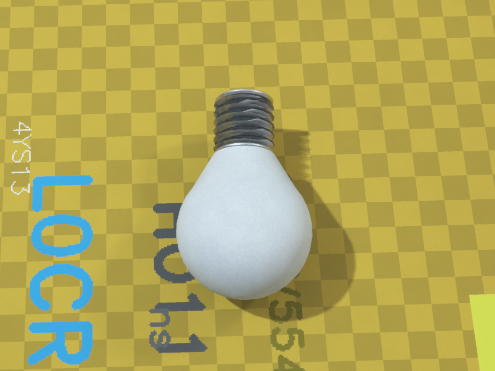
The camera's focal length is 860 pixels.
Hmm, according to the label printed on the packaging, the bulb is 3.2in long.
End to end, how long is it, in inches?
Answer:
3.2
